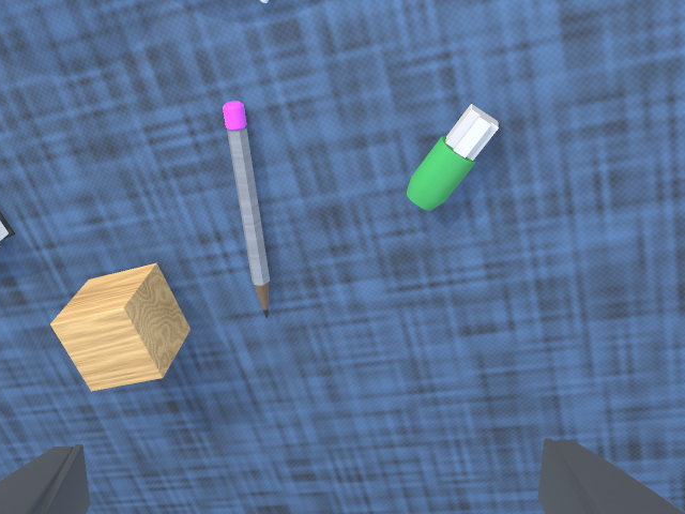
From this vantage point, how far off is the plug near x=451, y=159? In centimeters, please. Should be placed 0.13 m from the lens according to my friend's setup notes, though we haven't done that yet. 25.4
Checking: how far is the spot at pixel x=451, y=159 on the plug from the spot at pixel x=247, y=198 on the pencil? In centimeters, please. 8
